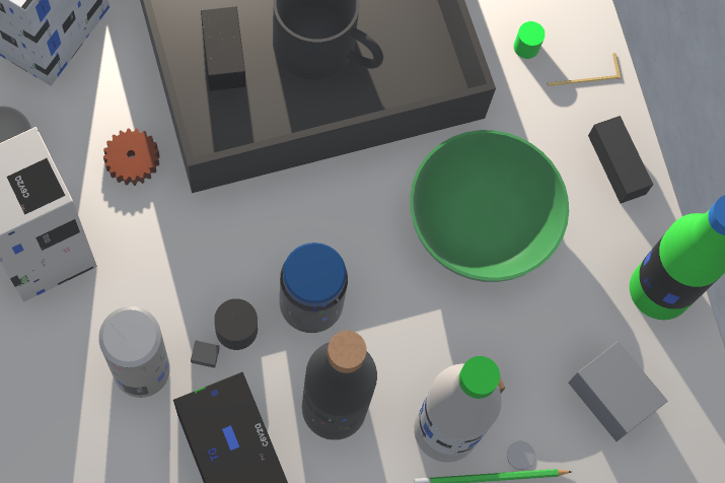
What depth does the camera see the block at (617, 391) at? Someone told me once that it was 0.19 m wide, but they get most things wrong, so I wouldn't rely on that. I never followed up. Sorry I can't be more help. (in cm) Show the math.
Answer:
Real span ≈ 5.8 cm
Opposite edges: (592, 411), (642, 371)
Span in pixels = √((642 − 592)² + (411 − 371)²) = 64 px
Focal length ≈ 1480 px
Distance from the camera = focal length × real span / span in pixels = 1480 × 5.8 / 64 = 134.1 cm
